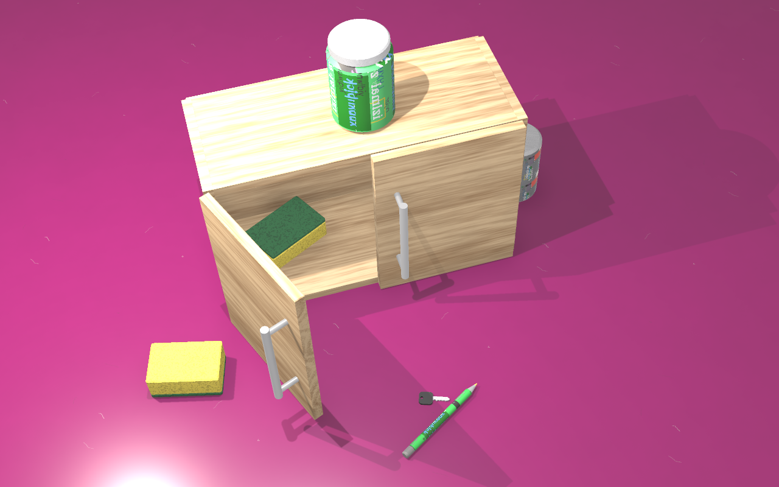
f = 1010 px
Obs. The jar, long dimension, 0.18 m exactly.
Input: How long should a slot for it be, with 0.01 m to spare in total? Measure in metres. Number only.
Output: 0.19
